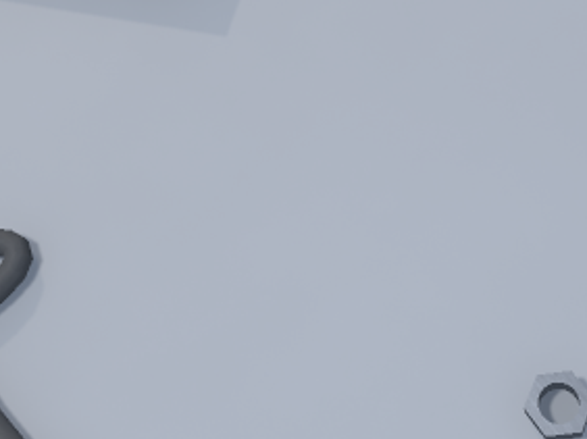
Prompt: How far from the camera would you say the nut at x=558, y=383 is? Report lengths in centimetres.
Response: 23 centimetres

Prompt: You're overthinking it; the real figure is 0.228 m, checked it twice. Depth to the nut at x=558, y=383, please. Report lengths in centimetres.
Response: 22.8 centimetres

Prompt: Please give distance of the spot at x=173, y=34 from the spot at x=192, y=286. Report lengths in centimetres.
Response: 7.1 centimetres

